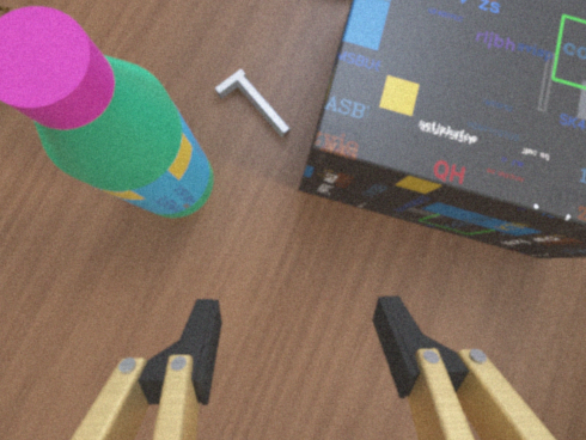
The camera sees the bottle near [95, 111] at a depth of 9.1 centimetres.
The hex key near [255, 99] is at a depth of 20.2 centimetres.
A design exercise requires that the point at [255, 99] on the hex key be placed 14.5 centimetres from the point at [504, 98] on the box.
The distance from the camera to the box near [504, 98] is 13.8 centimetres.
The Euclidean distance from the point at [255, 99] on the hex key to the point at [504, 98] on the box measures 13.9 centimetres.
